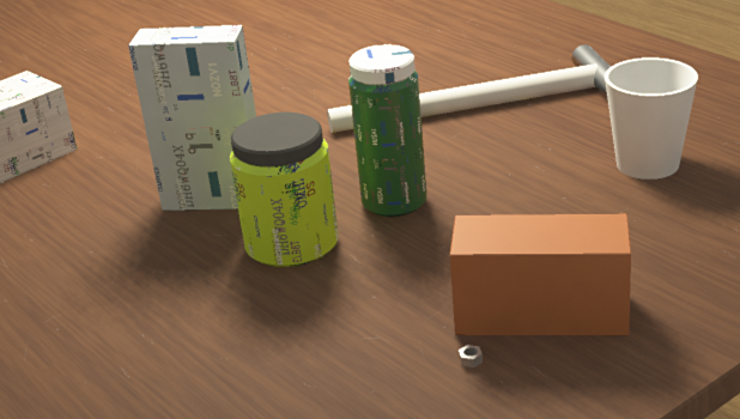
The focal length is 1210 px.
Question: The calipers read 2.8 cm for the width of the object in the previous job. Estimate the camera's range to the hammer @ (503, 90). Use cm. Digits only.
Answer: 127.9

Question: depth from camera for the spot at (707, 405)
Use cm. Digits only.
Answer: 86.7

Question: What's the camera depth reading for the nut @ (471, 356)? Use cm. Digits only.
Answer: 91.6

